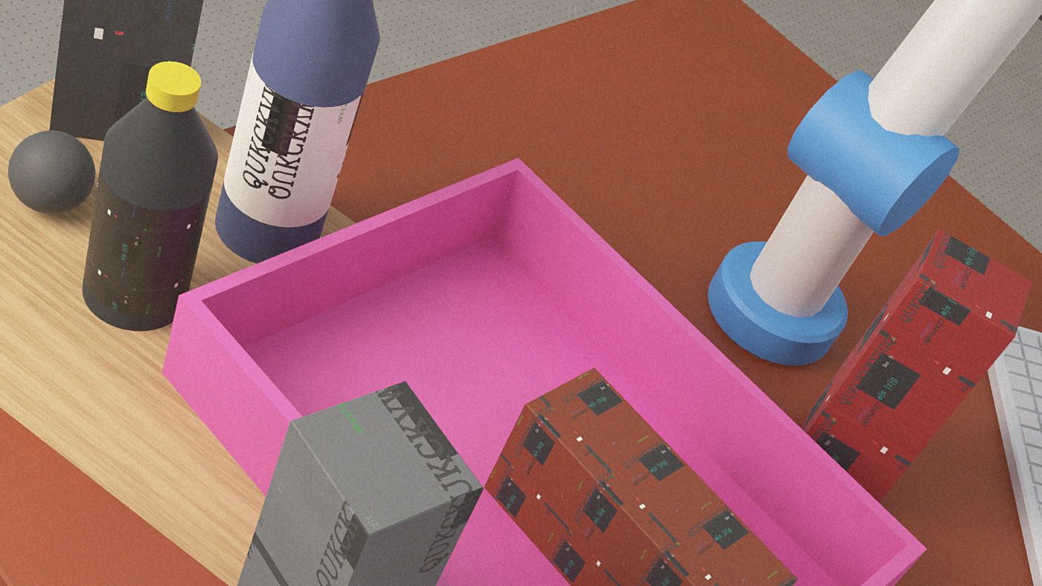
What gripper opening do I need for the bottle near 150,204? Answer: 7 cm
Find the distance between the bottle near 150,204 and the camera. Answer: 88 cm
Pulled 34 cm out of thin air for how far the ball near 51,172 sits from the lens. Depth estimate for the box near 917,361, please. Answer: 97 cm
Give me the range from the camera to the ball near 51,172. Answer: 97 cm
